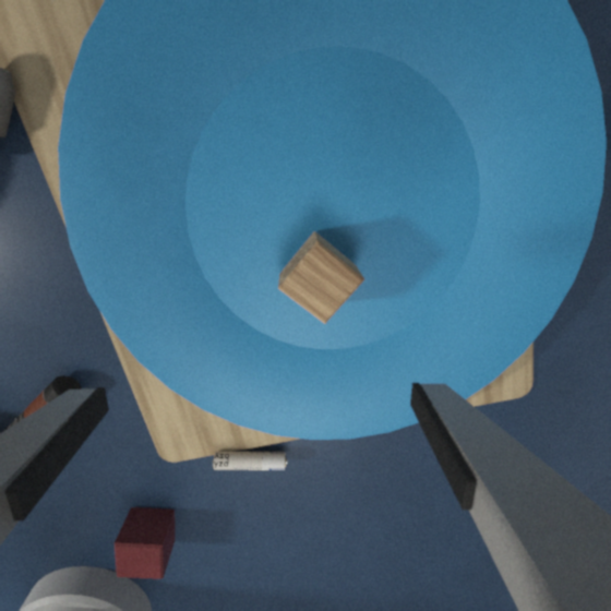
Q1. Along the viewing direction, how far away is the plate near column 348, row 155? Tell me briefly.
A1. Close to 18.7 cm.

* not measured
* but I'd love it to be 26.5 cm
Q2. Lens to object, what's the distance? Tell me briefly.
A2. 18.7 cm from the camera.

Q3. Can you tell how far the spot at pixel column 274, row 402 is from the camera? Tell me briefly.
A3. It's roughly 22.3 cm from the lens.

